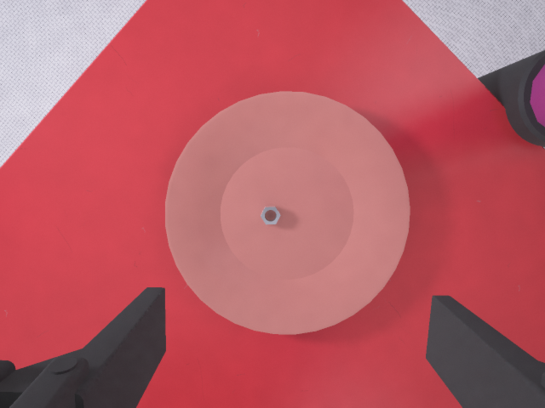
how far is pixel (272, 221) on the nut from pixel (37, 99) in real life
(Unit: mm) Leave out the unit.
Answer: 1068
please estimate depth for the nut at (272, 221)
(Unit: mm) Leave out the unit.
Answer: 321
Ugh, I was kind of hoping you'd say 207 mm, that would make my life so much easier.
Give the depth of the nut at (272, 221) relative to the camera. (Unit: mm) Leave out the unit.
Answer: 321
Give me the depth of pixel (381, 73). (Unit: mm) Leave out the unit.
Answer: 324
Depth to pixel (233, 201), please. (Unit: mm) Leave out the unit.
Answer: 327
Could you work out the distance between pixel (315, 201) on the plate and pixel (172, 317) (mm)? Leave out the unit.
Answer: 179
